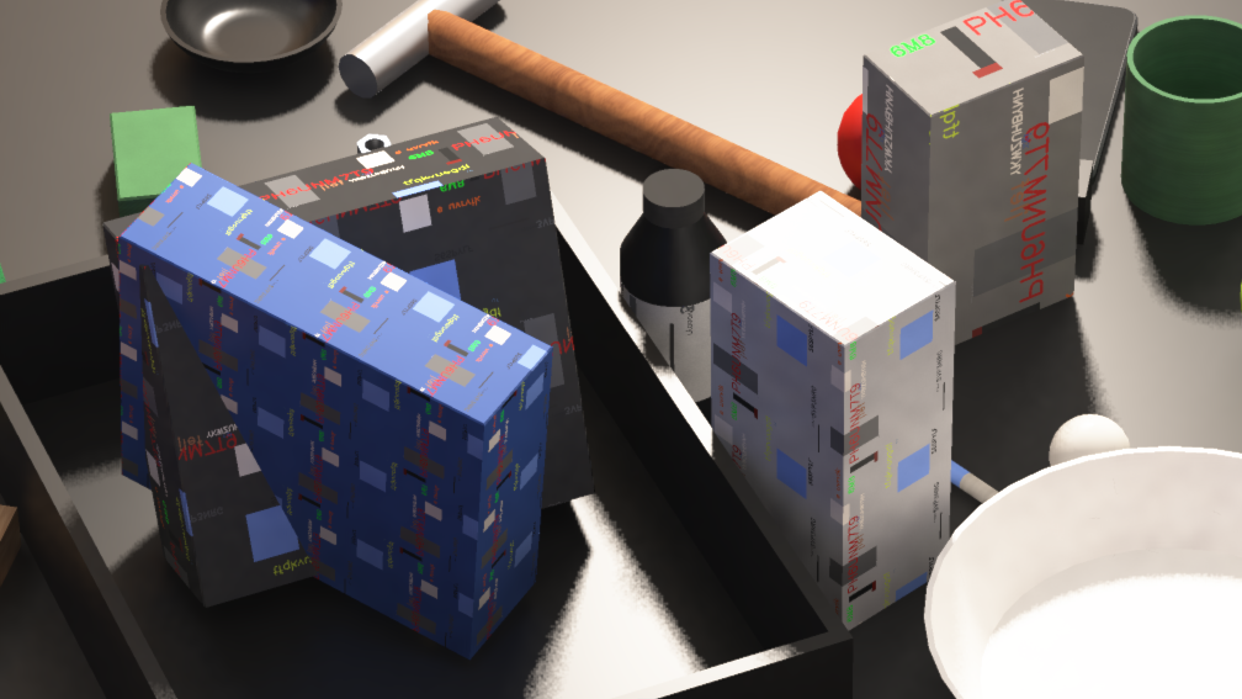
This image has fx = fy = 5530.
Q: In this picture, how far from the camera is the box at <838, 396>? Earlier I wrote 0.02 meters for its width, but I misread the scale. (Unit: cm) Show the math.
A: Physical span ~ 11.5 cm
Edges: (711, 411), (951, 411)
Span in pixels = 951 - 711 = 240 px
Distance = focal length * physical span / span in pixels = 5530 * 11.5 / 240 = 265.0 cm
